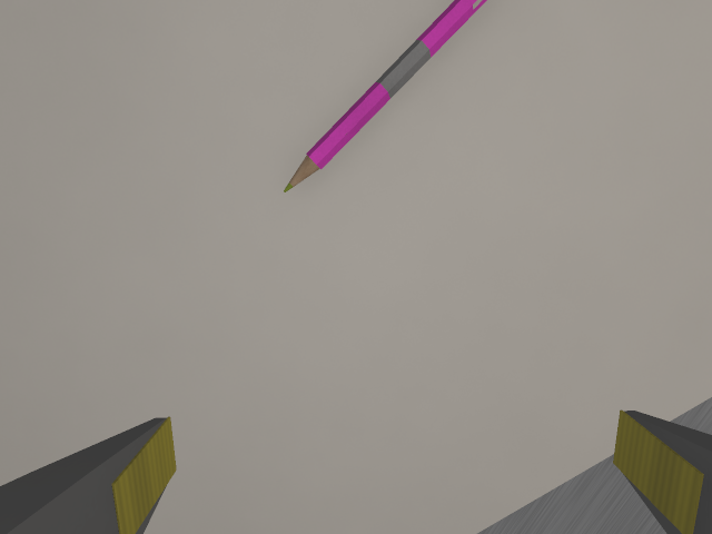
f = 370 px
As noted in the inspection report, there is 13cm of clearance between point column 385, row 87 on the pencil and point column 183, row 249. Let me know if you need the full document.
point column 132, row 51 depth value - 17.5cm
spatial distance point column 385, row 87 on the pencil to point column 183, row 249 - 13cm
